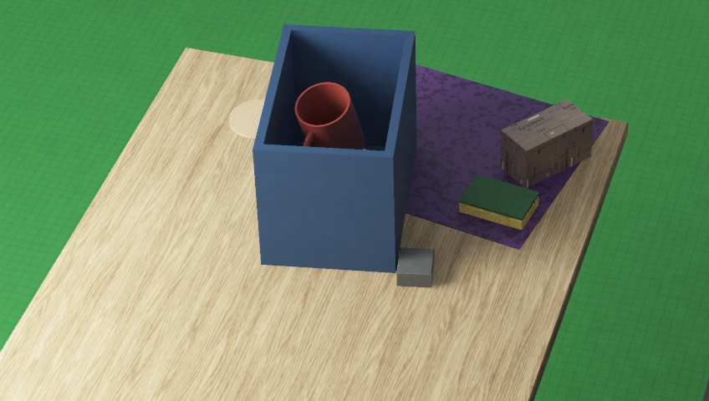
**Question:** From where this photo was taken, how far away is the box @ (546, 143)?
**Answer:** About 3.46 m.

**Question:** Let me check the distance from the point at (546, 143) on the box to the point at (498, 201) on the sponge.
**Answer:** About 0.12 m.

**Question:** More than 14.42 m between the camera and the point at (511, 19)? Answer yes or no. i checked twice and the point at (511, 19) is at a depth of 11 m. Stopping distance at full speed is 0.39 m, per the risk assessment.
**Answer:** No.

